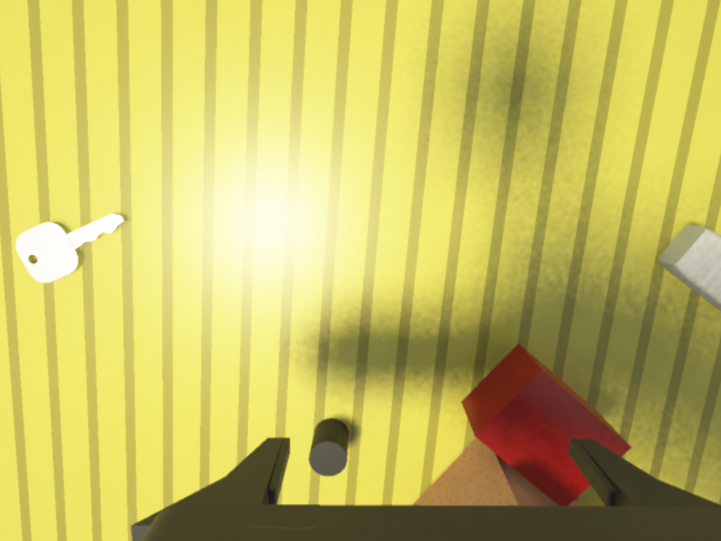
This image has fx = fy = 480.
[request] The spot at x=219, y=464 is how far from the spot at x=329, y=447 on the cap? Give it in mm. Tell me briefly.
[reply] About 60mm, straight-line.
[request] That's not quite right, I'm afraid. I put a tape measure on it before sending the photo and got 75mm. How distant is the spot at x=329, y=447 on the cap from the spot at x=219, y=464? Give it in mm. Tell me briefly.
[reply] Using the given value, 75mm.
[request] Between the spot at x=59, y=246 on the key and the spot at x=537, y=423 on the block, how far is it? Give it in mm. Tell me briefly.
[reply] Straight line: 255mm.
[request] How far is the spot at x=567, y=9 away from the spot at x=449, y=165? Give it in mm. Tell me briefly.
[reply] Straight line: 88mm.
